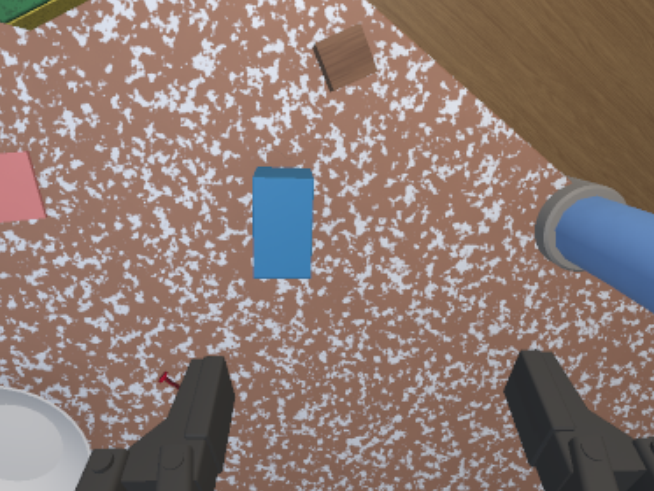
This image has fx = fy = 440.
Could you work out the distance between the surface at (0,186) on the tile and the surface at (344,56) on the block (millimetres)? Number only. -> 317
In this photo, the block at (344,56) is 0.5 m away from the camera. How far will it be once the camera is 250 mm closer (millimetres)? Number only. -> 250
